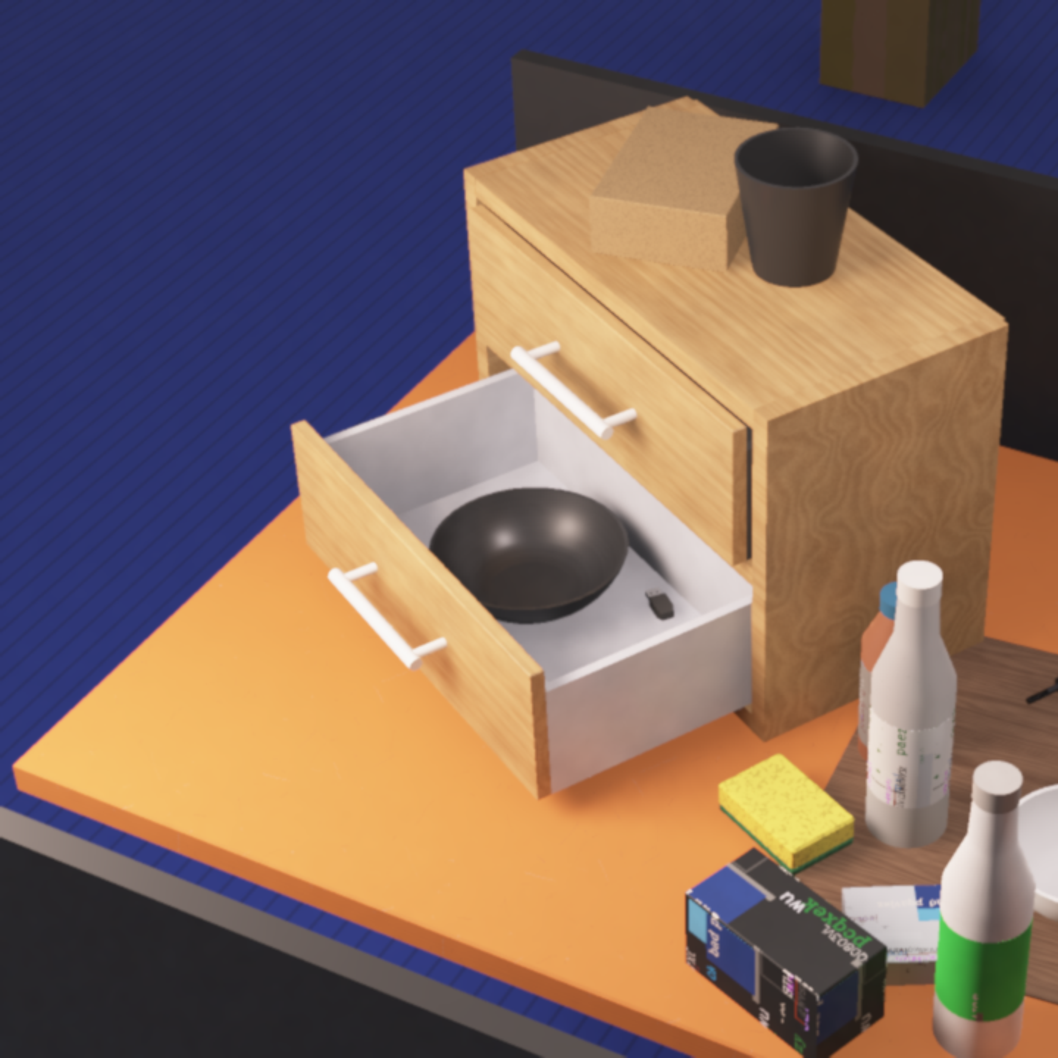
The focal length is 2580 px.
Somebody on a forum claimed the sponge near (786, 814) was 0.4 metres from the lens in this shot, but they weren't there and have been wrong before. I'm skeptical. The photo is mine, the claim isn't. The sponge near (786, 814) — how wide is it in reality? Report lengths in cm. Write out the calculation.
Depth: about 187.9 cm
Edges: (757, 844), (814, 783)
Size in the image = sqrt((814 - 757)^2 + (844 - 783)^2) = 83 px
Physical size = depth * size in the image / focal length = 187.9 * 83 / 2580 = 6.0 cm
